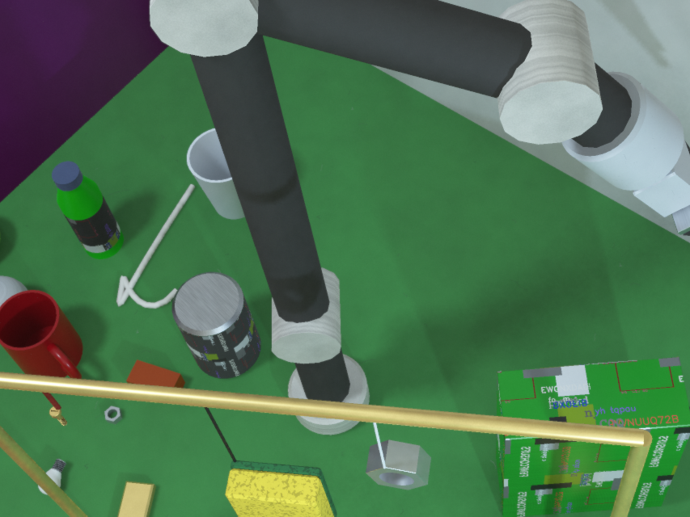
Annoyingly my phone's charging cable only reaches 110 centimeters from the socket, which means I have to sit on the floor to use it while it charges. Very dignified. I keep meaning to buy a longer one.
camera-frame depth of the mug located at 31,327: 126.1 centimeters
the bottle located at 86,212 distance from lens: 123.7 centimeters
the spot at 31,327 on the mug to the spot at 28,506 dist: 20.3 centimeters
